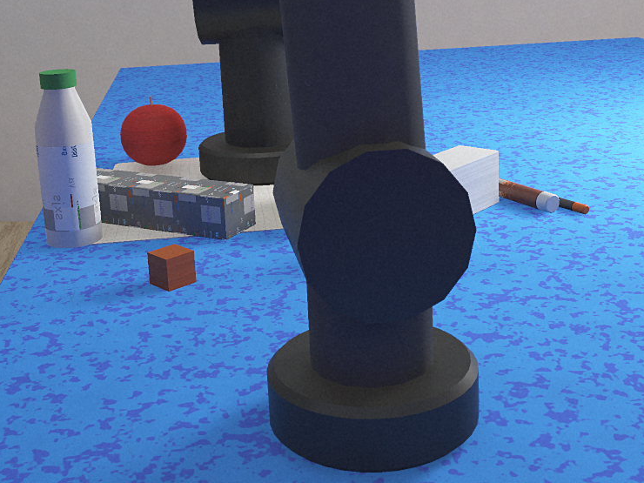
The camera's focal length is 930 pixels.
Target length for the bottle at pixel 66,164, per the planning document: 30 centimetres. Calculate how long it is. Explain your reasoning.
Distance ≈ 79.2 cm
Edge pixels: (56, 70), (75, 246)
Size in the image = sqrt((75 - 56)^2 + (246 - 70)^2) = 177 px
Physical size = distance * size in the image / focal length = 79.2 * 177 / 930 = 15.1 cm
